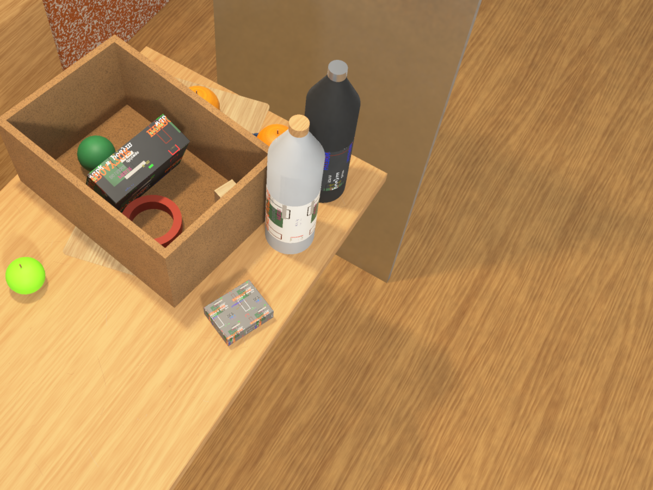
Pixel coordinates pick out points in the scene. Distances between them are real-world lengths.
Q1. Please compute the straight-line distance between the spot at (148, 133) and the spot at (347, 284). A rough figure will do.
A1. 1.09 m

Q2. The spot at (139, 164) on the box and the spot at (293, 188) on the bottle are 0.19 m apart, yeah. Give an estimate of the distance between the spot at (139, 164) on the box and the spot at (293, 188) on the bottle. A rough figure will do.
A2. 0.19 m

